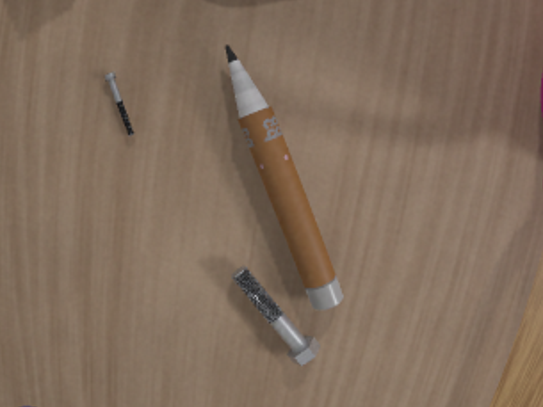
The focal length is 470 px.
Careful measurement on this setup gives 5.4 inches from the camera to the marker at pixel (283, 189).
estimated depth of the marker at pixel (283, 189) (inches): 5.4
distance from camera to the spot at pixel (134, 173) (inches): 5.7
